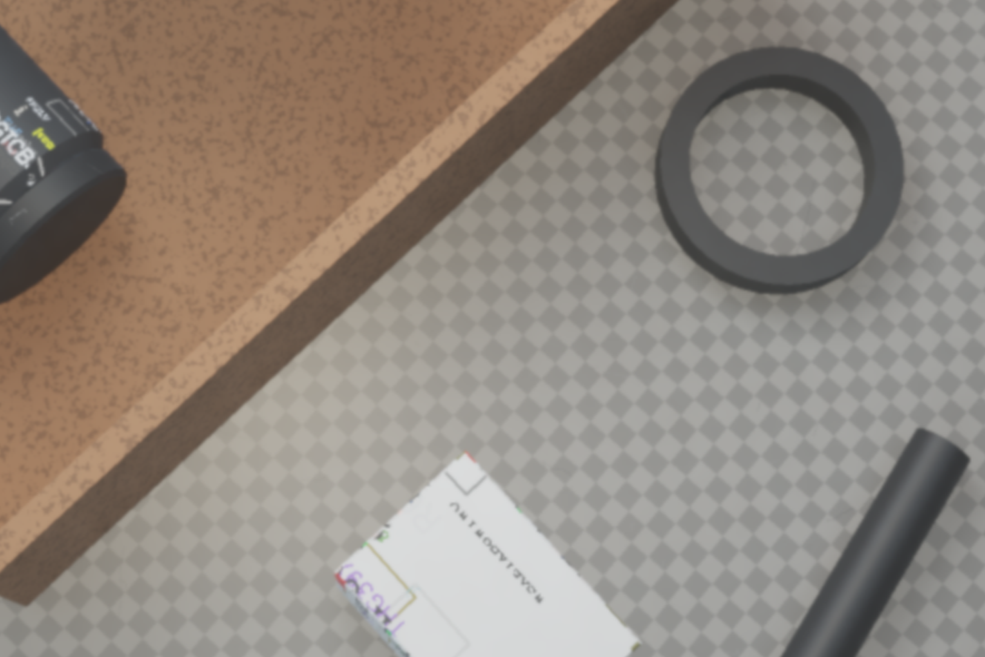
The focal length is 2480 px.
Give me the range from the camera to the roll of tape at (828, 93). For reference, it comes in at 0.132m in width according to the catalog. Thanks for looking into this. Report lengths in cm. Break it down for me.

Actual span ≈ 13.2 cm (your figure)
Opposite edges: (690, 257), (865, 82)
Span in pixels = √((865 - 690)² + (257 - 82)²) = 247 px
Distance from the camera = focal length × actual span / span in pixels = 2480 × 13.2 / 247 = 132.5 cm
